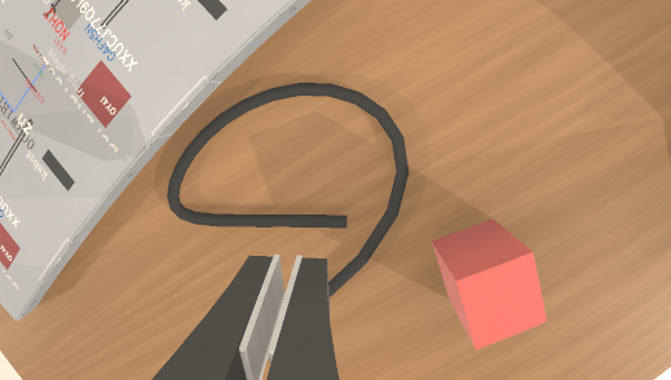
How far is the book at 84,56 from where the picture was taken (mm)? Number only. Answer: 135
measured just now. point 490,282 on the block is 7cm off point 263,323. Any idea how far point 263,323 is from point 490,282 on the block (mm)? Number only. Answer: 70
